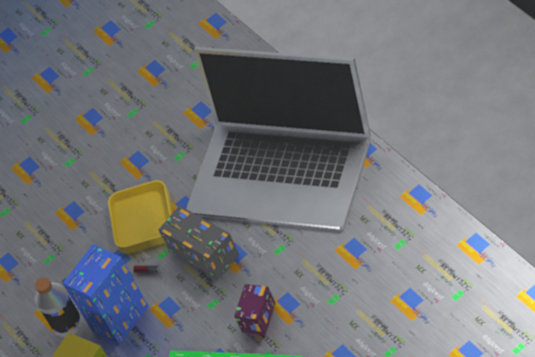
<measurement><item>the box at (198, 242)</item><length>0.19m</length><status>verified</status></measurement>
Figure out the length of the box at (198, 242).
0.19m

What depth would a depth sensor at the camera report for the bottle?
4.5m

